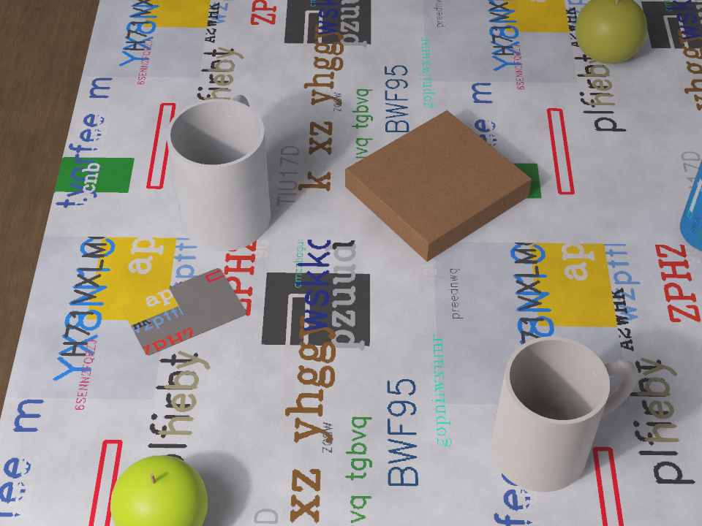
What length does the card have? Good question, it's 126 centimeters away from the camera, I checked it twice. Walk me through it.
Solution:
Distance = 126.0 cm (as stated)
Endpoints: (134, 331), (232, 290)
Size in pixels = √((232 - 134)² + (331 - 290)²) = 106 px
Focal length ≈ 1150 px
Physical size = distance × size in pixels / focal length = 126.0 × 106 / 1150 = 11.6 cm
